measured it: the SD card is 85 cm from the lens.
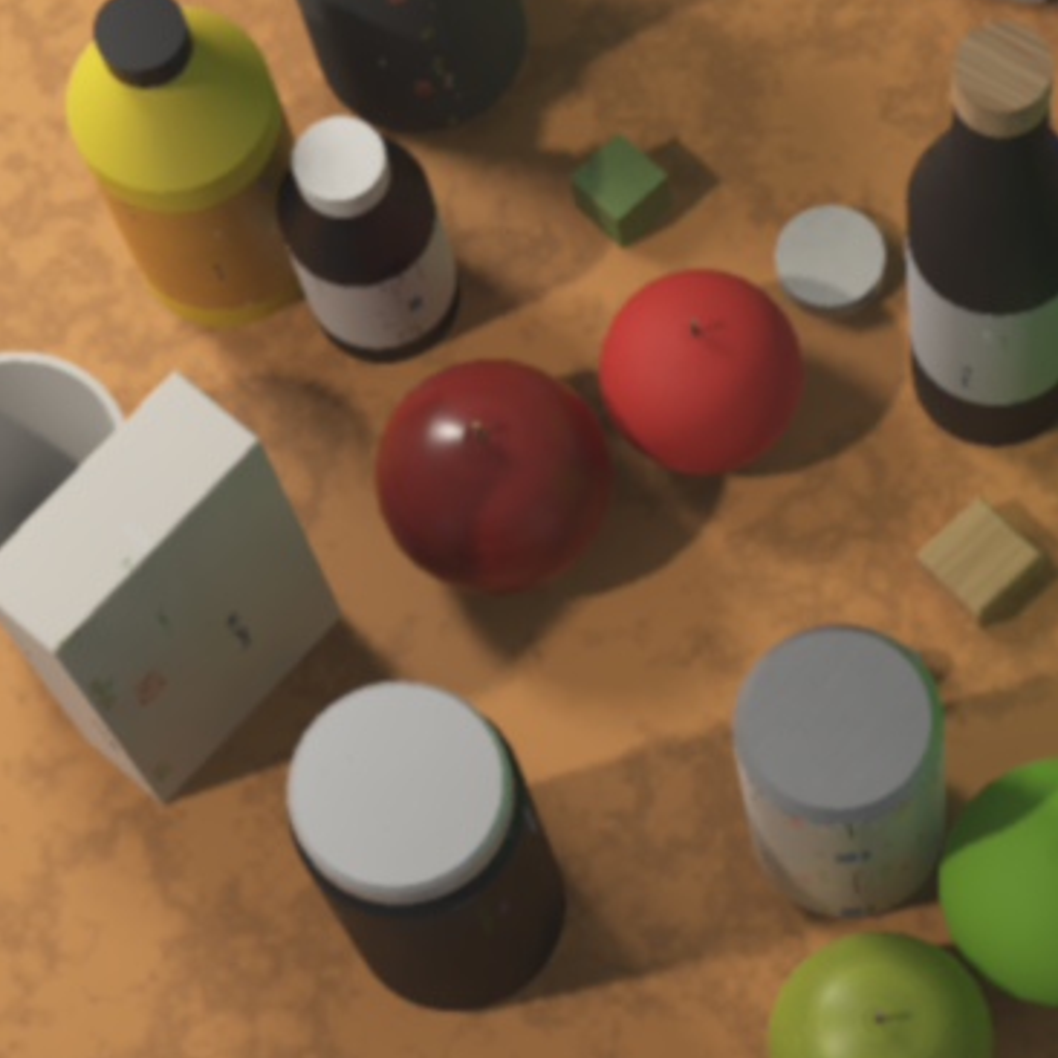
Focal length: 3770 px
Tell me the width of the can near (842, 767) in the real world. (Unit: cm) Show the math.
Distance from the camera ≈ 116.8 cm
Edges: (738, 768), (943, 768)
Size in pixels = 943 − 738 = 205 px
Real size = distance from the camera × size in pixels ÷ focal length = 116.8 × 205 ÷ 3770 = 6.4 cm
